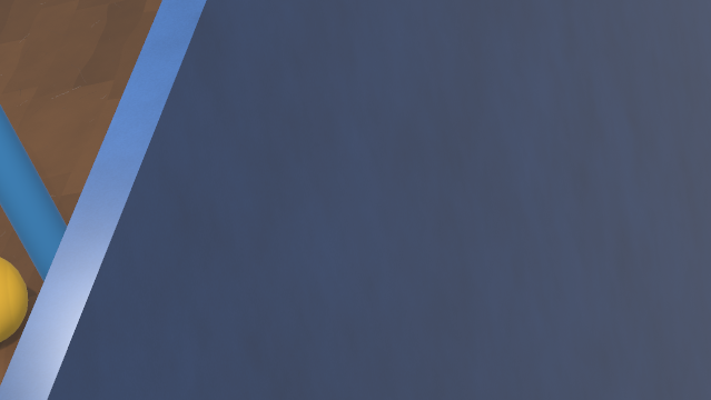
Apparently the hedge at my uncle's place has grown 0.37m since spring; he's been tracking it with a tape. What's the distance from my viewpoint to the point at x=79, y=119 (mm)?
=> Around 1945 millimeters
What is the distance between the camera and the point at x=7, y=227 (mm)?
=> Around 1864 millimeters
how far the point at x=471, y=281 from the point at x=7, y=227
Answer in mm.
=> Around 736 millimeters
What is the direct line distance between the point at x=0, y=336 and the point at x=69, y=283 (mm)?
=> Around 886 millimeters
